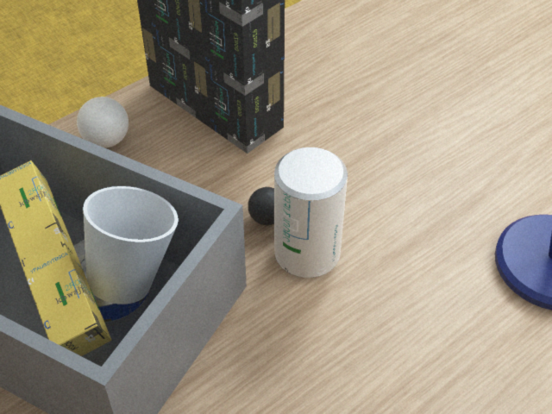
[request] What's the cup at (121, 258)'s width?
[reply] Edge to edge, the cup at (121, 258) spans 2.7 in.
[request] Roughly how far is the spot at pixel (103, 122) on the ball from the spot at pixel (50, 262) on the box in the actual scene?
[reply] The direct distance between the spot at pixel (103, 122) on the ball and the spot at pixel (50, 262) on the box works out to 9.1 in.
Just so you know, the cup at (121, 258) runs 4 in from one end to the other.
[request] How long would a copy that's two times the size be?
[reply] It works out to 8 in.
